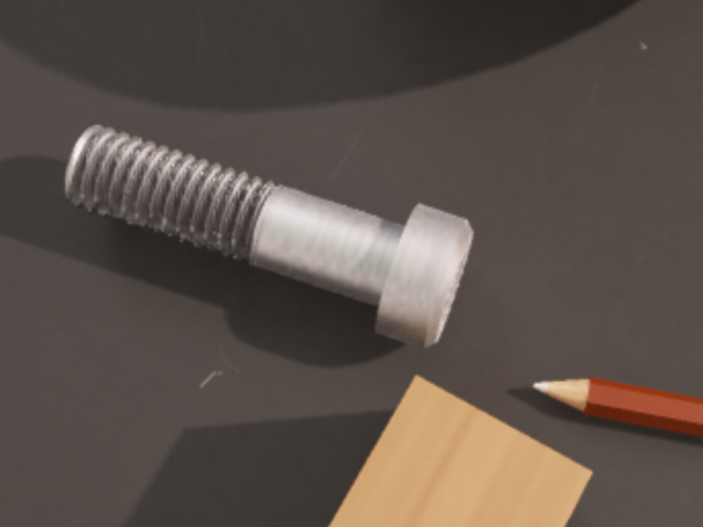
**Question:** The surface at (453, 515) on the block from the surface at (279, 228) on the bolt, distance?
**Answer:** 0.061 meters

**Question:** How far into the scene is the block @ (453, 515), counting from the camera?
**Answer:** 0.183 meters

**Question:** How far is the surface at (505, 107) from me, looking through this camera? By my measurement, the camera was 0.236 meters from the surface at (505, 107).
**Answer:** 0.236 meters

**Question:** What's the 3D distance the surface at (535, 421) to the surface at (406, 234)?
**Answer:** 0.045 meters

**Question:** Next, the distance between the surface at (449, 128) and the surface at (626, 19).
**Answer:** 0.045 meters

